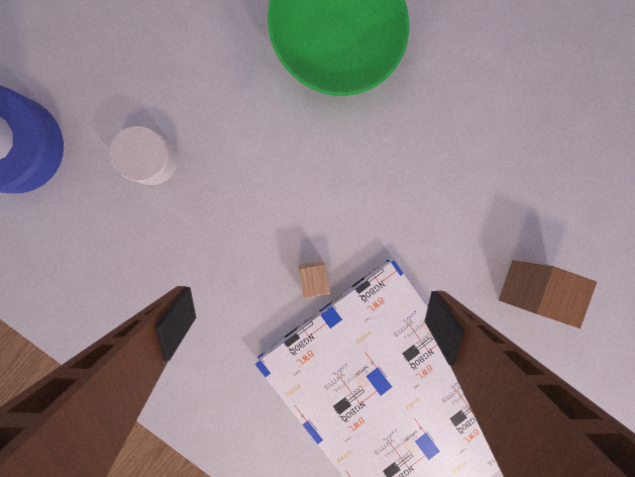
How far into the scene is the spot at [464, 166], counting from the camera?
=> 27 centimetres.
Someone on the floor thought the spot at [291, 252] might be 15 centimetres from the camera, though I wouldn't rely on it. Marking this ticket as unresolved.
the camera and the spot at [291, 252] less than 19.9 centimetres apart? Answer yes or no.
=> No.
